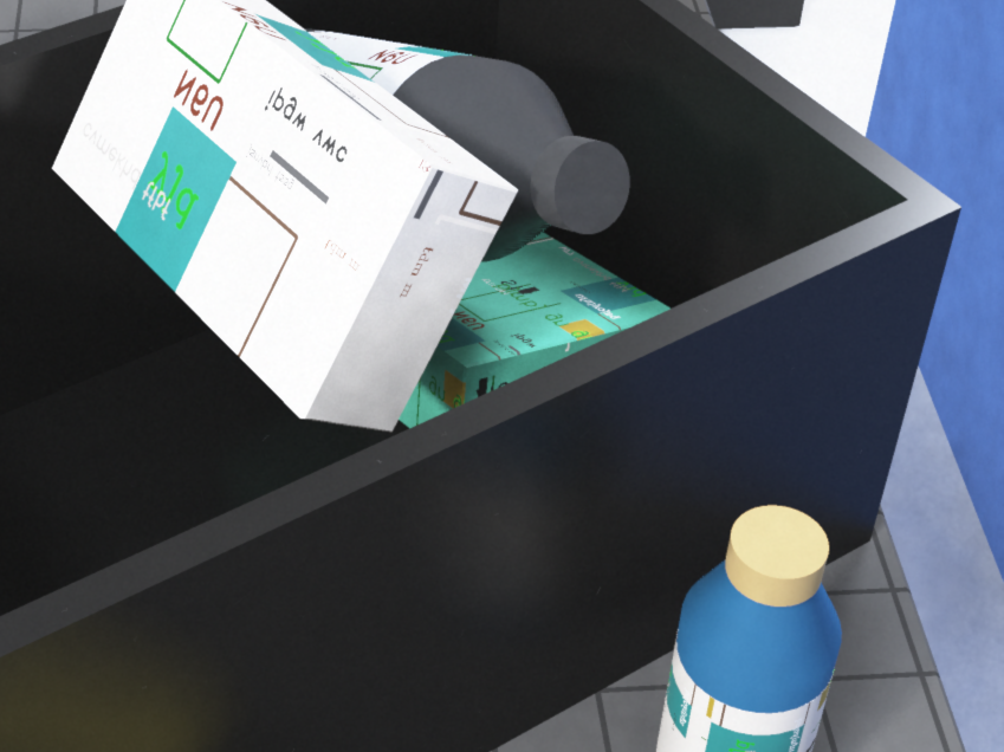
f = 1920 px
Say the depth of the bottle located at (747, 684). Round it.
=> 0.6 m
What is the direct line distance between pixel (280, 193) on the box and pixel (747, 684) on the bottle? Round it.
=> 0.21 m
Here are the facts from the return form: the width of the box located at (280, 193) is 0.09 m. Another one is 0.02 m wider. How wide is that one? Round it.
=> 0.11 m
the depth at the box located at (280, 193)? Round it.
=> 0.57 m
